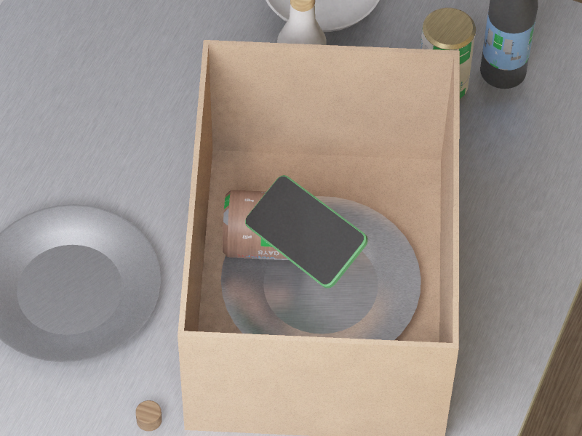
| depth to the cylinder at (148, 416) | 2.37 meters |
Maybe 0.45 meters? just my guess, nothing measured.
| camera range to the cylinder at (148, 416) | 2.37 meters |
